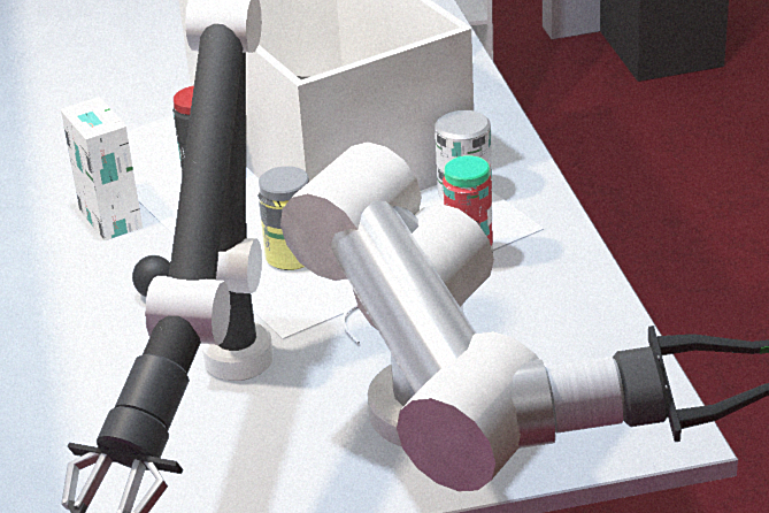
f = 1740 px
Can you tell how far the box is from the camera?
2.32 m
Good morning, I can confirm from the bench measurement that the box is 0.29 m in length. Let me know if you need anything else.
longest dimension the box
0.29 m
